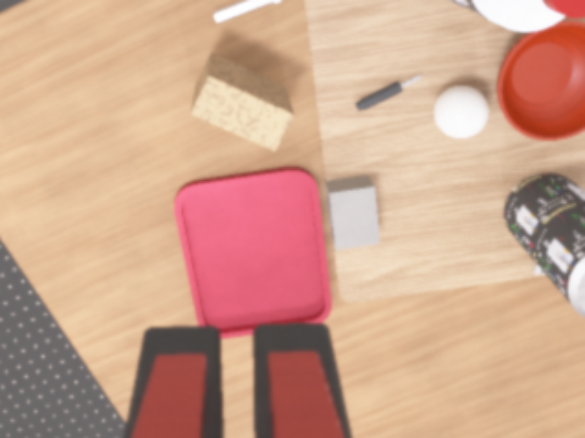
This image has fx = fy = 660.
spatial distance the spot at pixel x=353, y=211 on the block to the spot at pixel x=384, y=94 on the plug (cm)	9.7
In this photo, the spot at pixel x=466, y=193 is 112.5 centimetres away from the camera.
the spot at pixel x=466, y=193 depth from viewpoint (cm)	112.5
